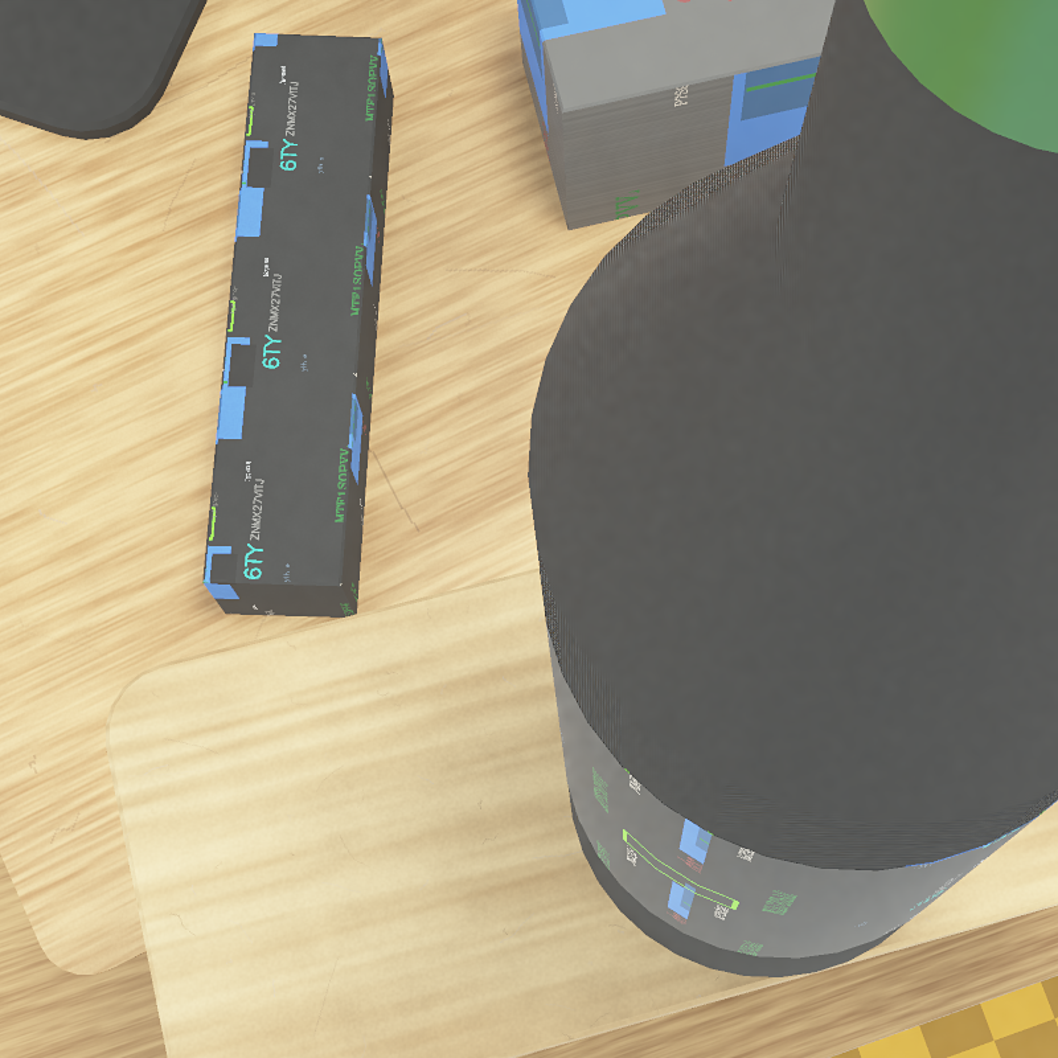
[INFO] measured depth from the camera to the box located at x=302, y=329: 63.2 centimeters
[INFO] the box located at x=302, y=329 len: 18.6 centimeters
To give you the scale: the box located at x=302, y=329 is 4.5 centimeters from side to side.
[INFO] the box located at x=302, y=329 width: 4.5 centimeters
